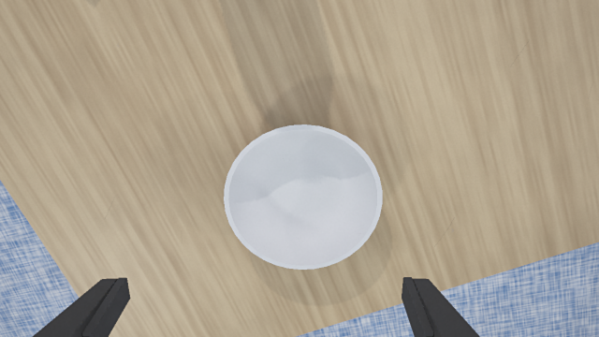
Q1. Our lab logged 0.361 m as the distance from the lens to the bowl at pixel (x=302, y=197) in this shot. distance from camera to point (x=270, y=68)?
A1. 0.331 m

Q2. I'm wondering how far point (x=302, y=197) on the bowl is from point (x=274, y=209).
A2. 0.025 m

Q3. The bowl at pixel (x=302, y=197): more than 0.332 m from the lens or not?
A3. yep

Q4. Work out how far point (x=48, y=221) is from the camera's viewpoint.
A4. 0.376 m

